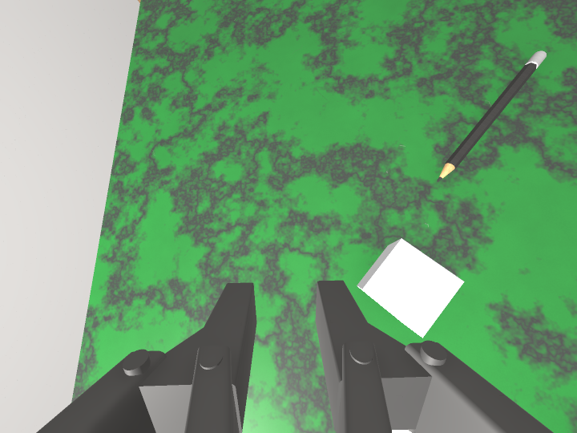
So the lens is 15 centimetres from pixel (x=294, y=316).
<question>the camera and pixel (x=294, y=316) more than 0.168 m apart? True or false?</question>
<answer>False</answer>
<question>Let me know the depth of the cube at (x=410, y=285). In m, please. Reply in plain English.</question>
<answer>0.112 m.</answer>
